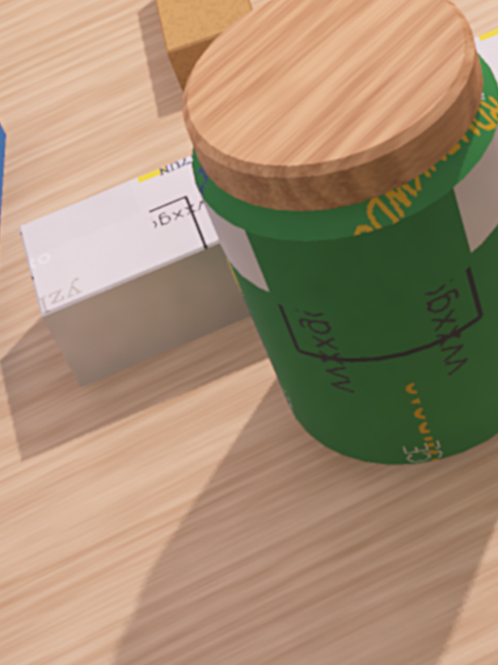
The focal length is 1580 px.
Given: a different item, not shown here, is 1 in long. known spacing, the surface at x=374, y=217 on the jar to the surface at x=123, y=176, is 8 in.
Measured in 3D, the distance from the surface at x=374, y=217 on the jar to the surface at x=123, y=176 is 8 in.
